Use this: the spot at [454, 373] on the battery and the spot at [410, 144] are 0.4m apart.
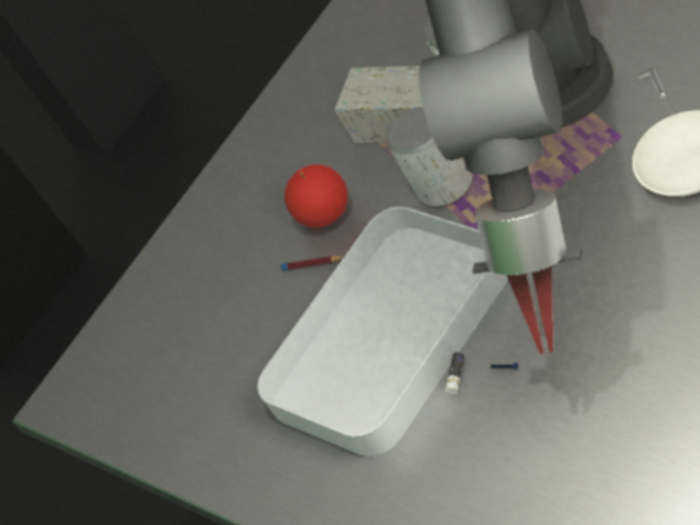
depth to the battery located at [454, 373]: 3.34m
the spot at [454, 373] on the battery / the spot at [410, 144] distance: 0.4m
